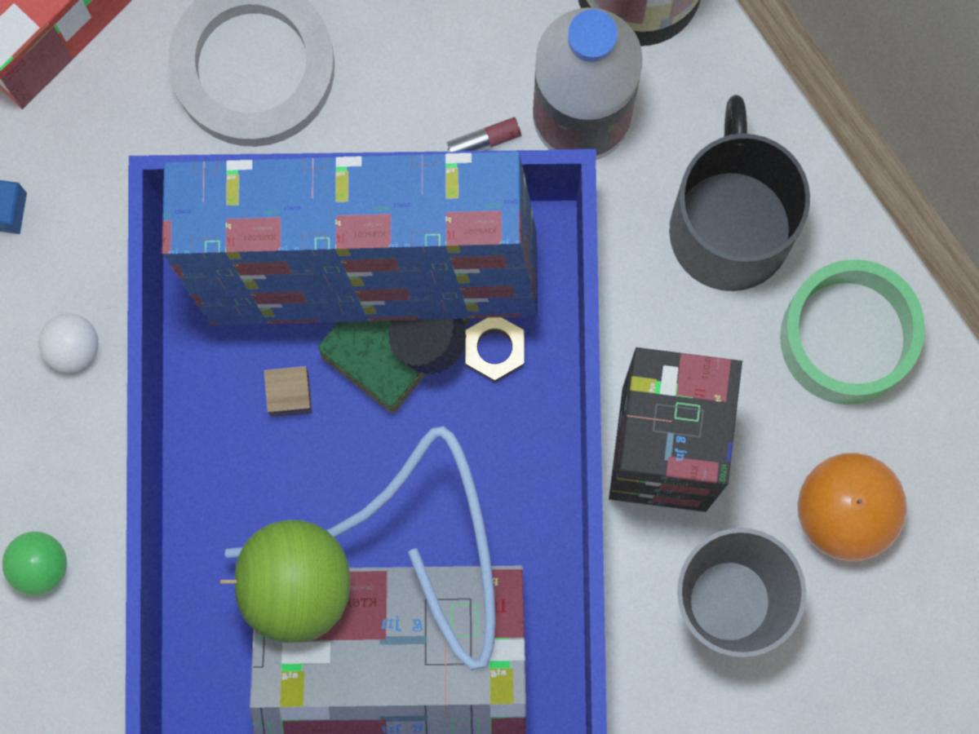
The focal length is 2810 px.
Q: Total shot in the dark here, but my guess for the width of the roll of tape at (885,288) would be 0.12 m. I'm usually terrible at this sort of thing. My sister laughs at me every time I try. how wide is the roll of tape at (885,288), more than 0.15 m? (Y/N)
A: N
